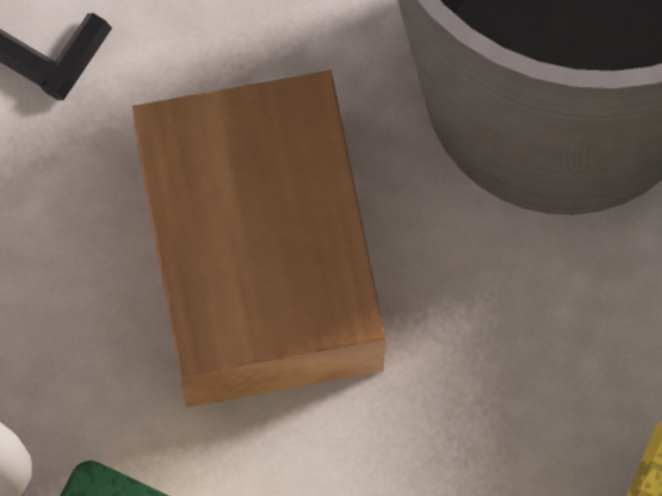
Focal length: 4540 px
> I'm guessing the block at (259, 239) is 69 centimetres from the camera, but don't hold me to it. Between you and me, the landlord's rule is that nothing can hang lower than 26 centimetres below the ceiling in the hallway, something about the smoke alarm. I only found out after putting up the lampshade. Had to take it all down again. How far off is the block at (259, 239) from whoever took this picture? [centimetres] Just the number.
84.4
